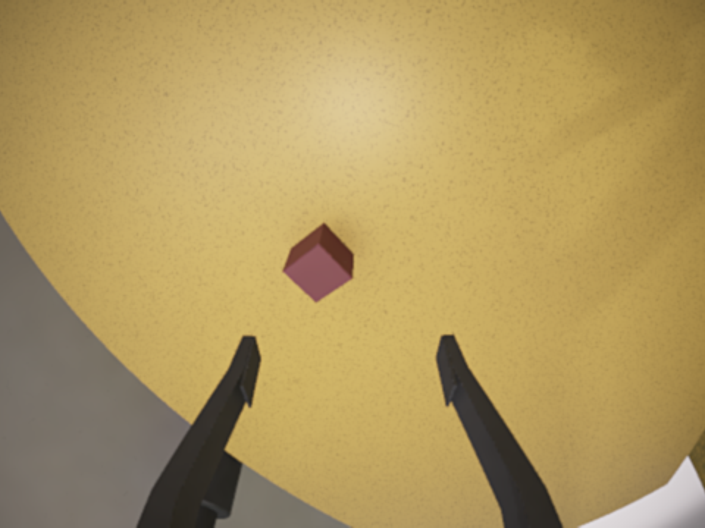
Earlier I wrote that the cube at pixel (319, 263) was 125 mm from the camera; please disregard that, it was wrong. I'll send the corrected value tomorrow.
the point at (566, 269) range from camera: 196 mm.
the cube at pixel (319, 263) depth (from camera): 170 mm.
